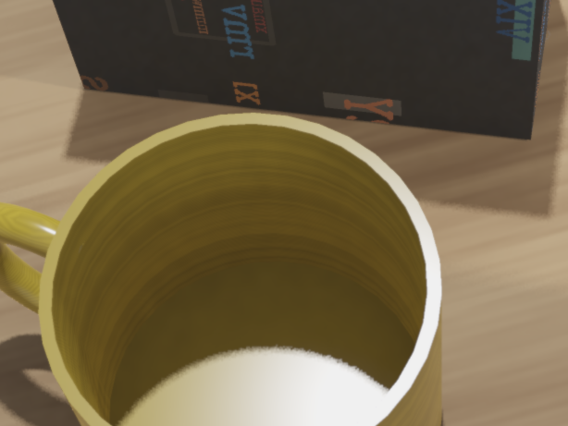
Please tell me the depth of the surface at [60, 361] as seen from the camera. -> 376 millimeters
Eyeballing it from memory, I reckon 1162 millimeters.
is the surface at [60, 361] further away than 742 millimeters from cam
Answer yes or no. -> no
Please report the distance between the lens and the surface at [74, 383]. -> 387 millimeters
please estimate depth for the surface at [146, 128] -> 495 millimeters
